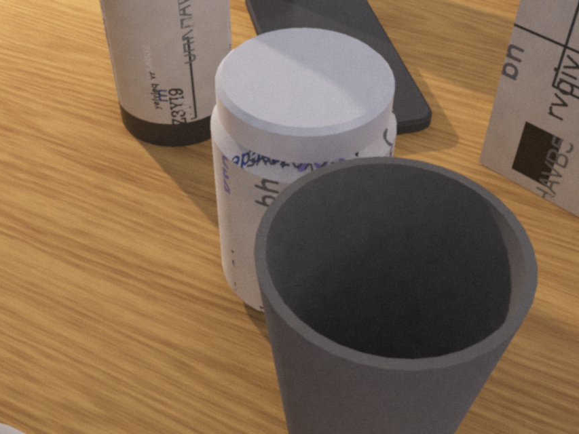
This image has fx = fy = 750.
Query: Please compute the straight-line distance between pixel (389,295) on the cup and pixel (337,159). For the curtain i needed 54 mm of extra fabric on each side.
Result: Around 49 mm.
